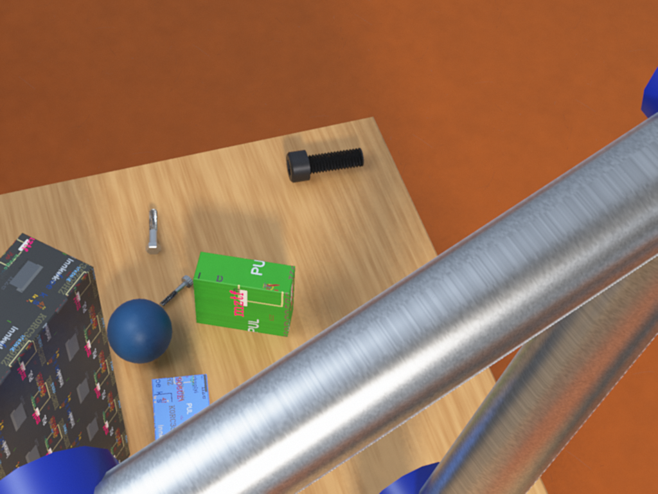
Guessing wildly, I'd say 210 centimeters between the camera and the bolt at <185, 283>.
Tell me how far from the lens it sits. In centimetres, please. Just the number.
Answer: 106.1
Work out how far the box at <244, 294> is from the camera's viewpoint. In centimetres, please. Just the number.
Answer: 99.6
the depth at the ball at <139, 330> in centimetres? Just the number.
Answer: 97.7
